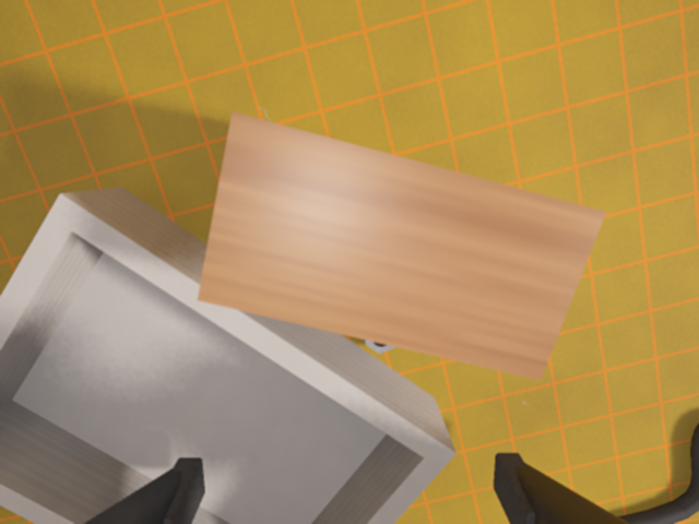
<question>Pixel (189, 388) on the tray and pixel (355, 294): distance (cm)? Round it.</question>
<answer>9 cm</answer>
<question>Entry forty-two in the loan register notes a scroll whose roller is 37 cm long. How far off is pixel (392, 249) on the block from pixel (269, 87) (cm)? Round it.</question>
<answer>7 cm</answer>
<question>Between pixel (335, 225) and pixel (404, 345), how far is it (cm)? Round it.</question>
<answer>3 cm</answer>
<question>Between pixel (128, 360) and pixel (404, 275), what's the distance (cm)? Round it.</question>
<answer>10 cm</answer>
